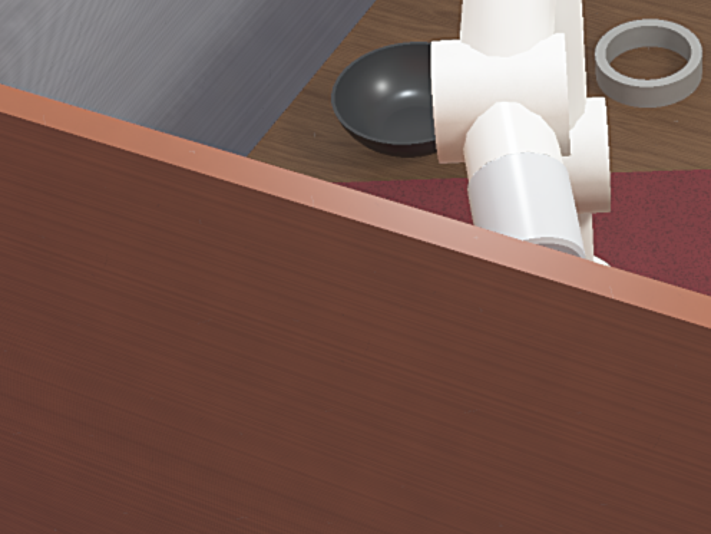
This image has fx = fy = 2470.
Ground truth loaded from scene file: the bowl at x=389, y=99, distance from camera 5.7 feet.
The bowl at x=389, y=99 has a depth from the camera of 5.7 feet.
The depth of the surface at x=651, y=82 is 5.6 feet.
